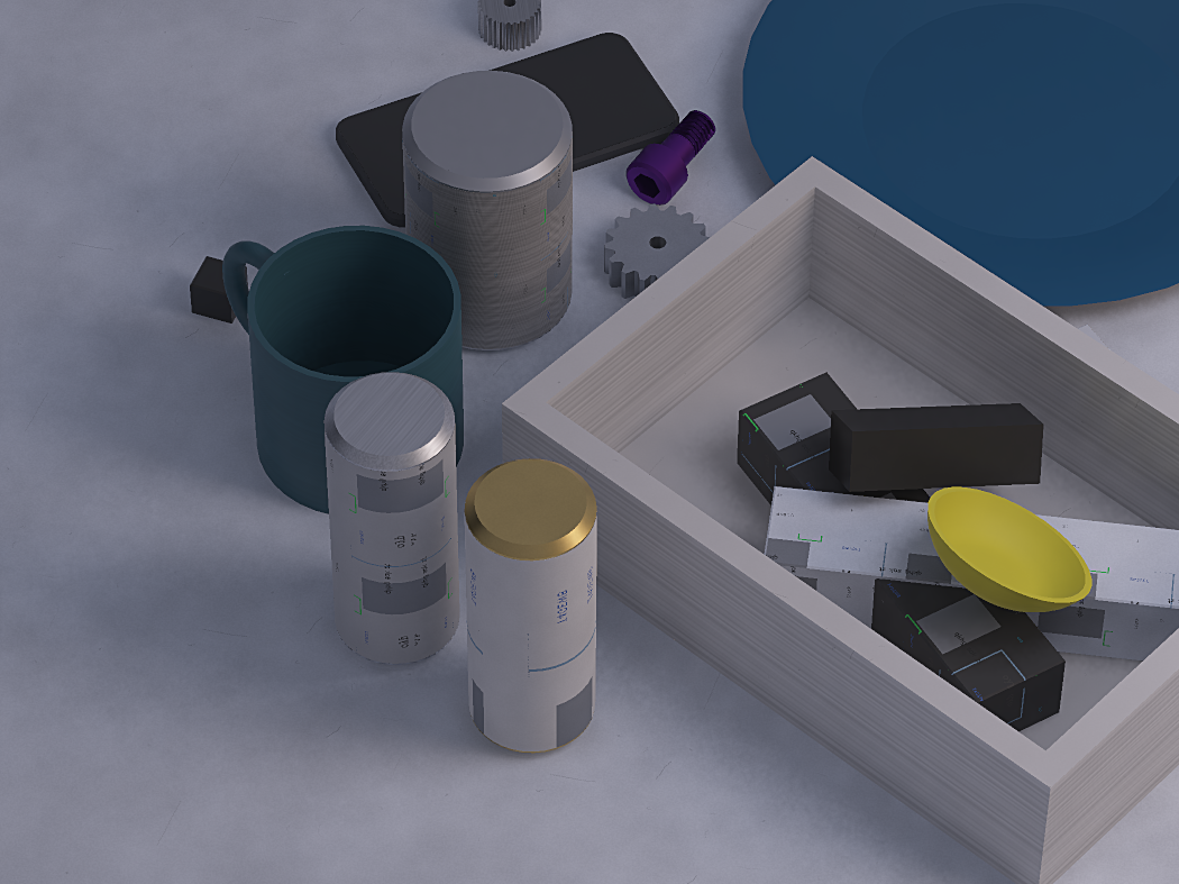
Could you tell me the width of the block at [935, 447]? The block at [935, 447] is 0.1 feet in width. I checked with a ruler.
0.1 feet.
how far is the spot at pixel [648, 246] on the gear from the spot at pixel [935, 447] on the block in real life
0.6 feet.
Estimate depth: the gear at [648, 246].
6.4 feet.
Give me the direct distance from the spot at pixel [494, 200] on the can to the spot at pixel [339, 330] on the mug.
0.3 feet.
